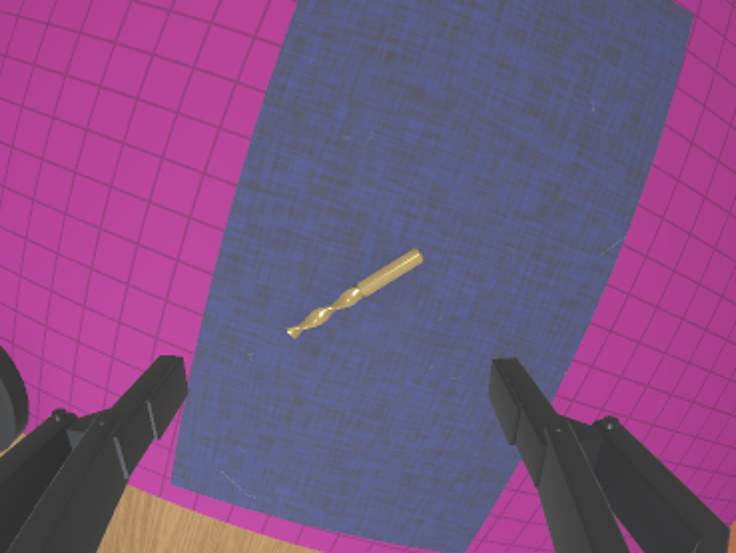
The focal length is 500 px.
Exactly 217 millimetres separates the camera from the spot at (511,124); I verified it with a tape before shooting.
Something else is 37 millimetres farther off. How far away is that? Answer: It works out to 254 millimetres.
